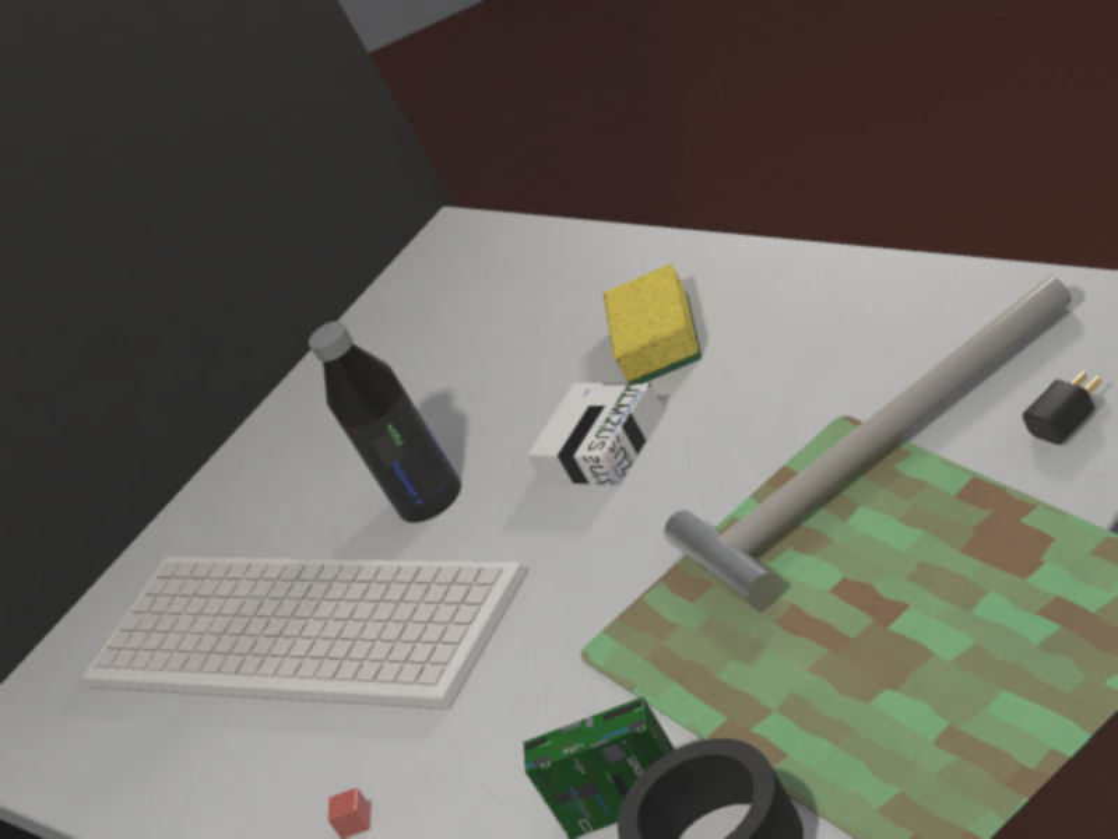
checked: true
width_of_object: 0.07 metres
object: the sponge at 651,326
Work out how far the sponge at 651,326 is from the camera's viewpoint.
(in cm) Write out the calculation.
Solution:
Real span ≈ 7.0 cm (as stated)
Edge pixels: (611, 342), (691, 309)
Span in pixels = √((691 - 611)² + (342 - 309)²) = 87 px
Focal length ≈ 2430 px
Depth = focal length · real span / span in pixels = 2430 · 7.0 / 87 = 195.5 cm
